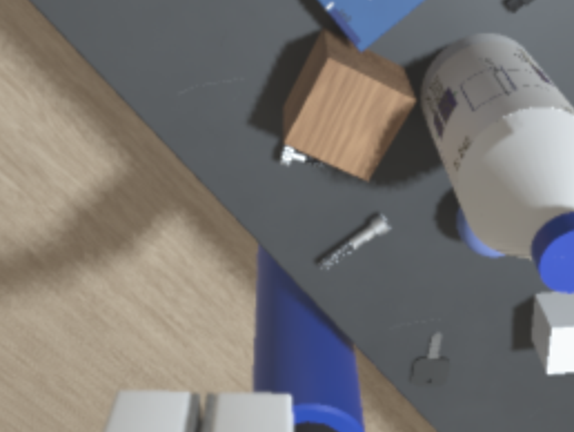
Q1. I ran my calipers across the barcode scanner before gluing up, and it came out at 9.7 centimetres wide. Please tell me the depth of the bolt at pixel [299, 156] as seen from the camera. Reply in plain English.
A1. Estimated at 46 centimetres.

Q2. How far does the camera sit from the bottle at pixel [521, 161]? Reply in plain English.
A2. 32 centimetres from the camera.

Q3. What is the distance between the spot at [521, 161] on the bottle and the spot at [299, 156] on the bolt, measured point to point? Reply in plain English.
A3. They're about 16.7 centimetres apart.

